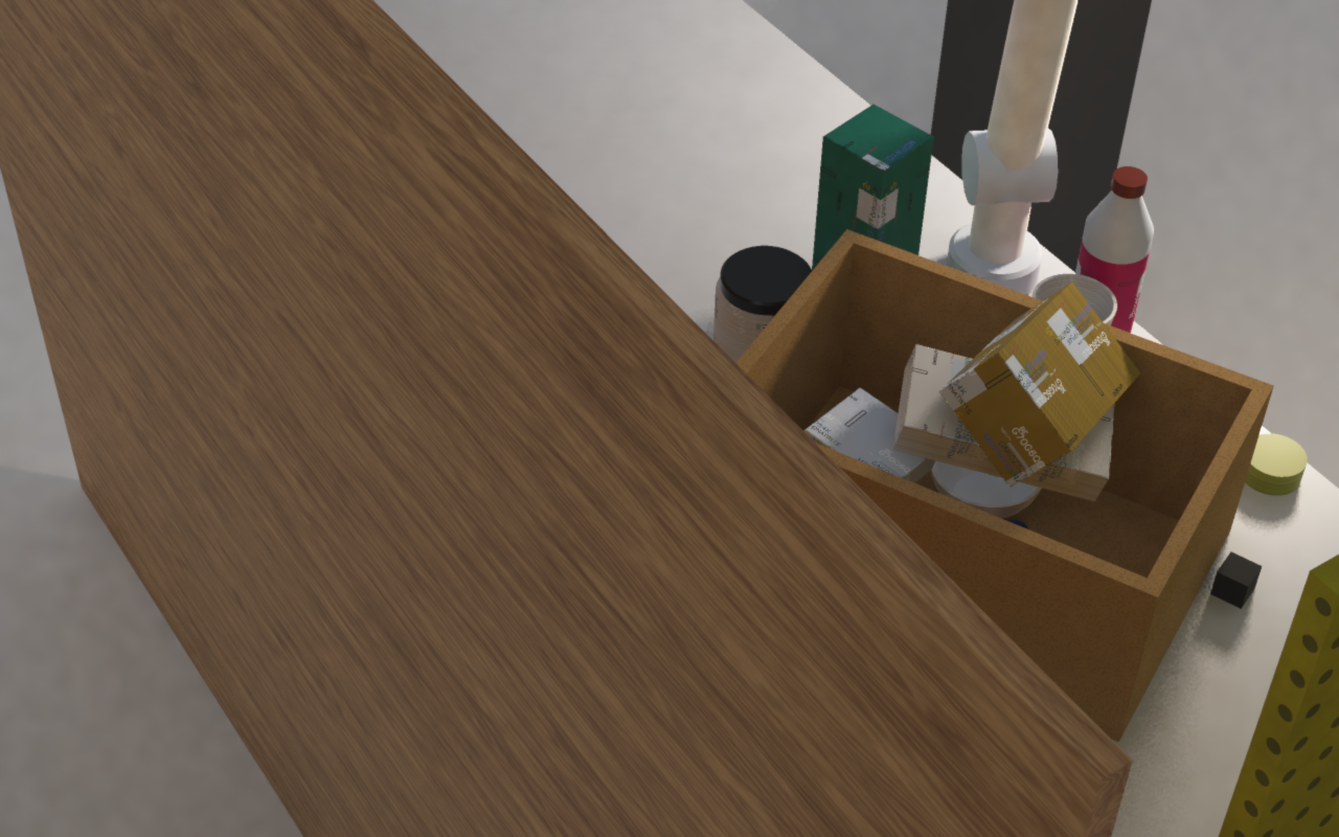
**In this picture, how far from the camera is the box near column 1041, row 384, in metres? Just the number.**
1.6

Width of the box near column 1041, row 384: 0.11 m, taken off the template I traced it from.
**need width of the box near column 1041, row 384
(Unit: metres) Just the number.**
0.11

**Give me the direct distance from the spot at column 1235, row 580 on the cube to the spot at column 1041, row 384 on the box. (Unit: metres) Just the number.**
0.27

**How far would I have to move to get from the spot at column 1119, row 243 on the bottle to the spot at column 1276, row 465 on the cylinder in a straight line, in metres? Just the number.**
0.24

